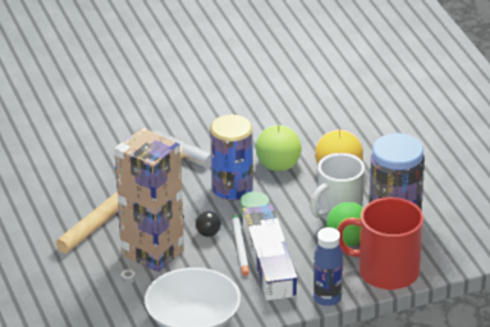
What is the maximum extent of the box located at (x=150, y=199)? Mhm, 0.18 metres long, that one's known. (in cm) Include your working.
Real size: about 18.0 cm, as given
No estimate is needed, so the answer is 18.0 cm.
